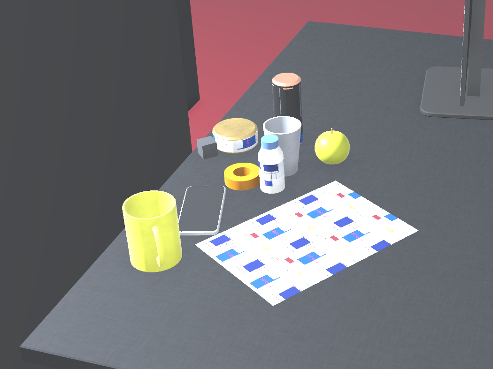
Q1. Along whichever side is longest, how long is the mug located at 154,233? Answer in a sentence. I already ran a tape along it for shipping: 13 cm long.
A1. It's 13 cm long.

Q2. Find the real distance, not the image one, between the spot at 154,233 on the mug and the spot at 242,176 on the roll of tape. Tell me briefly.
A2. 30 cm

